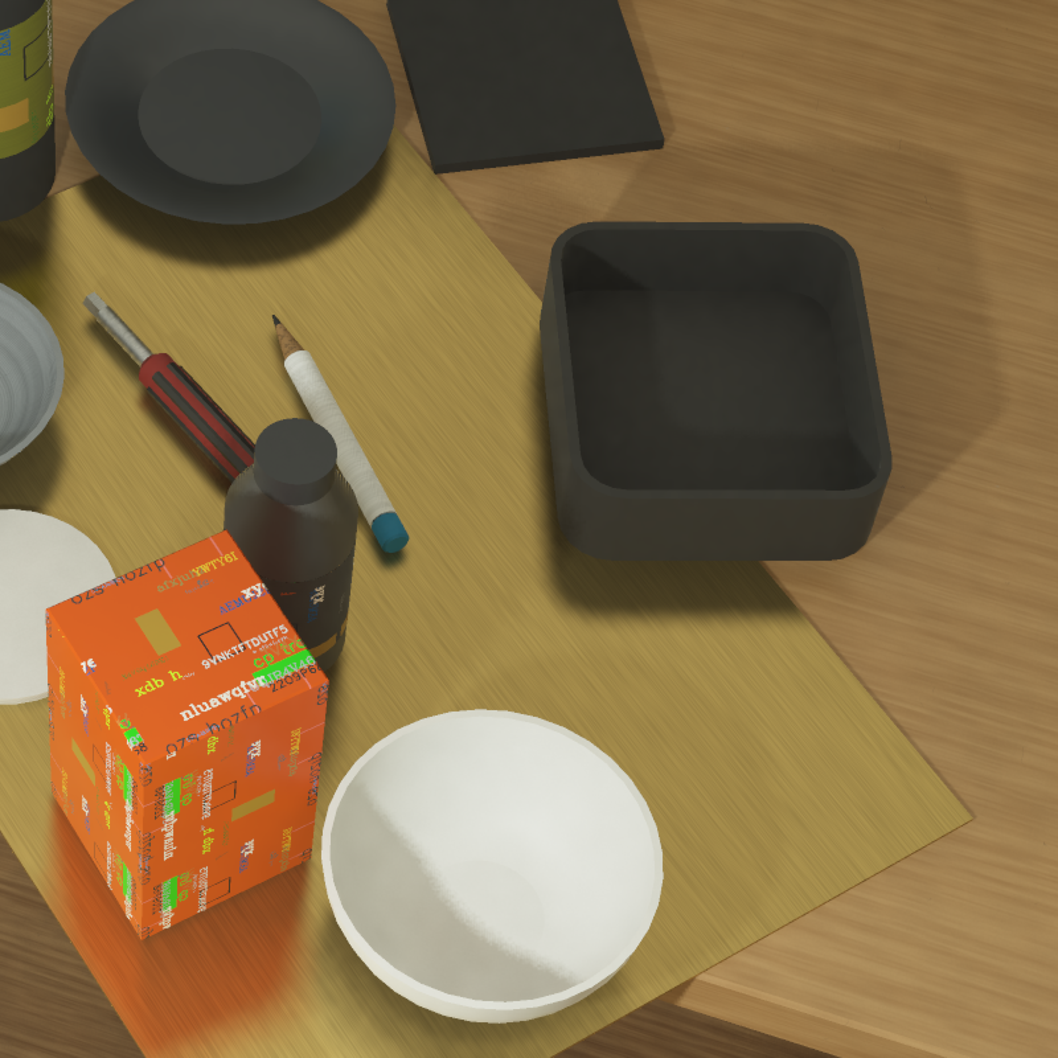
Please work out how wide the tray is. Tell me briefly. I'd say 13.3 centimetres.
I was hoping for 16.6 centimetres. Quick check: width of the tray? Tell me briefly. It measures about 13.3 centimetres.
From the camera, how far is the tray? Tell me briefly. It's roughly 132.5 centimetres from the lens.
